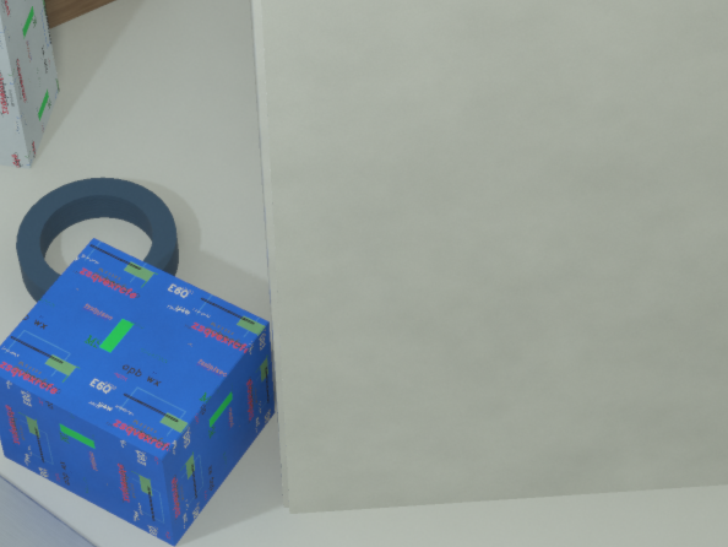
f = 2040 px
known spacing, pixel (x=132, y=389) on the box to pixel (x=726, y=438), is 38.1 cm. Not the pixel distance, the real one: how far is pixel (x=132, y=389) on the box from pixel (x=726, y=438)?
That's given as 38.1 cm.
